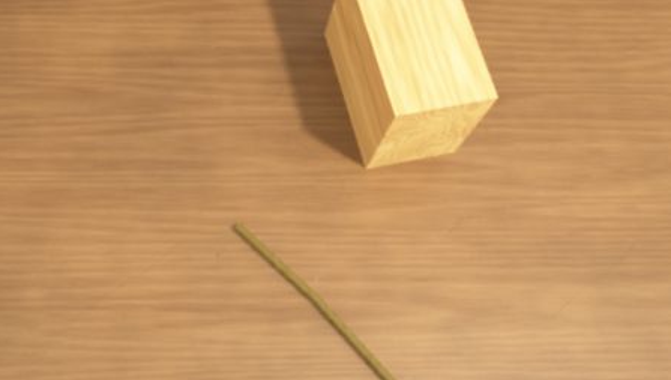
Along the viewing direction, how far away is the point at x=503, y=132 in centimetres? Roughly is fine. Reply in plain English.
The camera is separated from the point at x=503, y=132 by 31cm.
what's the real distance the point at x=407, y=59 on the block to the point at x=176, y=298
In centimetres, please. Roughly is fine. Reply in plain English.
Going straight from the point at x=407, y=59 on the block to the point at x=176, y=298 covers 11cm.
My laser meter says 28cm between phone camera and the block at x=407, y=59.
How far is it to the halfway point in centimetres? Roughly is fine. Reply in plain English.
It works out to 14cm.
